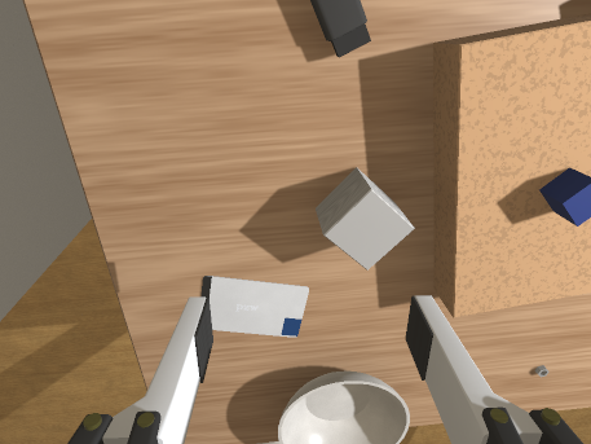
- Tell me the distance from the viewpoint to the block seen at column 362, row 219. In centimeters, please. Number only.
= 24.6
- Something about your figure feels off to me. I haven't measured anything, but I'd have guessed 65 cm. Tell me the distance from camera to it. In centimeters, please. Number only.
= 24.6
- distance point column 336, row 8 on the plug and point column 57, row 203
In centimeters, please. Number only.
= 78.8
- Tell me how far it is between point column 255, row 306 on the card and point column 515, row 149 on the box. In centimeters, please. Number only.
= 21.9
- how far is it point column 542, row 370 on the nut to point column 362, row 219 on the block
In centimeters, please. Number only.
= 27.8
